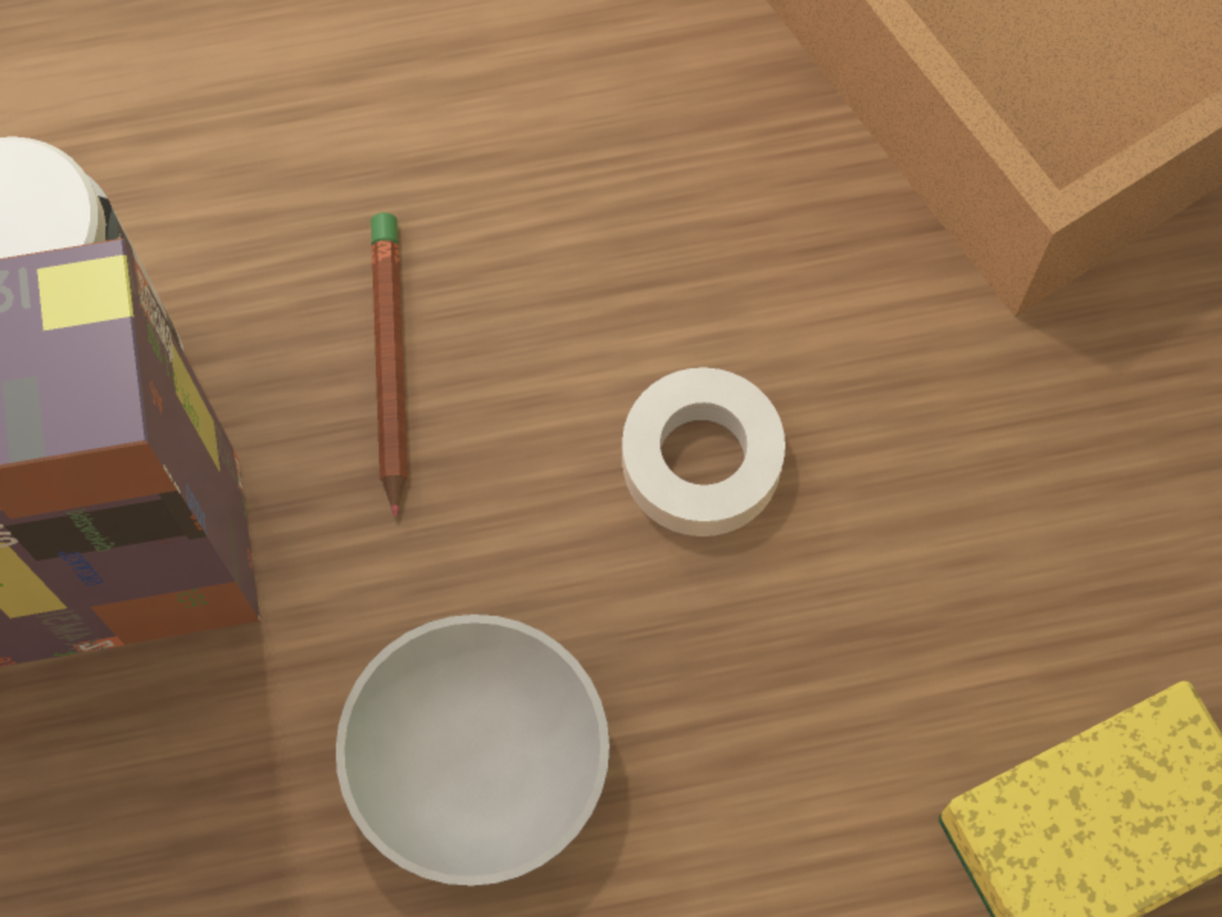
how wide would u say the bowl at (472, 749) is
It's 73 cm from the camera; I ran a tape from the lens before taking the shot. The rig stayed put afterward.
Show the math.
Depth ~ 73.0 cm (your figure)
Opposite edges: (336, 749), (608, 749)
Apparent span = 608 - 336 = 272 px
Focal length ~ 2130 px
Real span = depth * apparent span / focal length = 73.0 * 272 / 2130 = 9.3 cm
